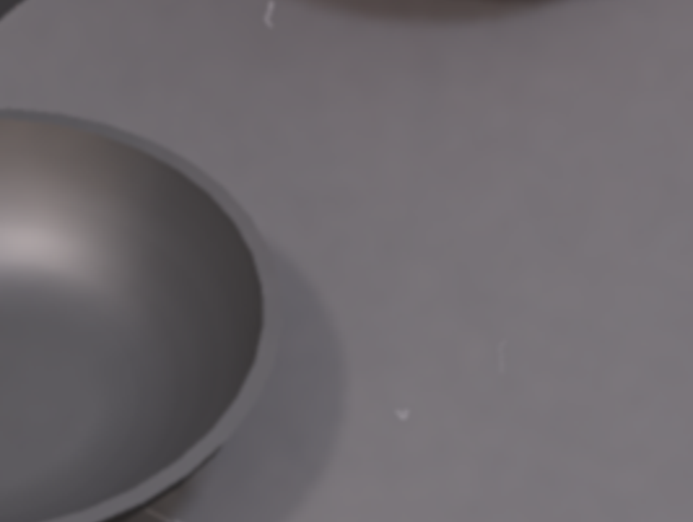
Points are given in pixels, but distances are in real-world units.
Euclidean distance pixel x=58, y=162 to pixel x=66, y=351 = 3.5 centimetres.
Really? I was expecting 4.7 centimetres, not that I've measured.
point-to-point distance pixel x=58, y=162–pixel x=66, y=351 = 3.5 centimetres.
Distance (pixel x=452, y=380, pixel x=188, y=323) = 4.6 centimetres.
